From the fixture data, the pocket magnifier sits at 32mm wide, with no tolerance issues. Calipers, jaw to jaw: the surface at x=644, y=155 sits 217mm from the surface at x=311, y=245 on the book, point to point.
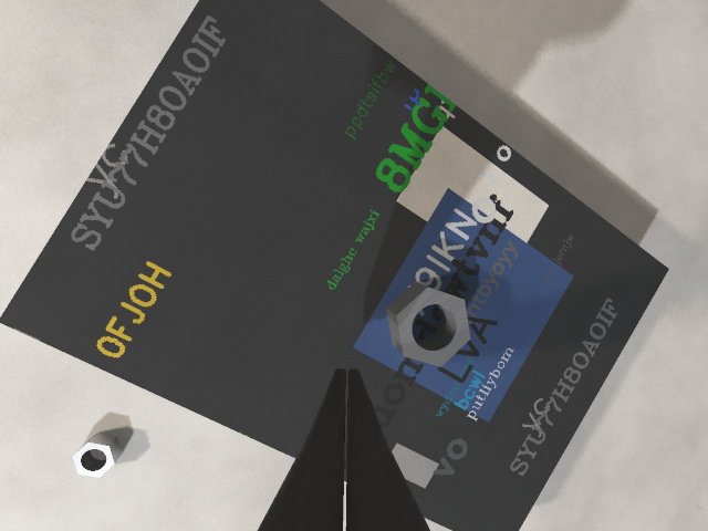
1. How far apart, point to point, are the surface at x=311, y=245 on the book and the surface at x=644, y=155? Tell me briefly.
Straight line: 217mm.
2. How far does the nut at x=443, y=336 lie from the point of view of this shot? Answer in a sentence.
It's 168mm away.
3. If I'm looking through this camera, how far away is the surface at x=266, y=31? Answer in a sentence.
The depth is 151mm.
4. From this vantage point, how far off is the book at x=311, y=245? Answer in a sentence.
That's 162mm.
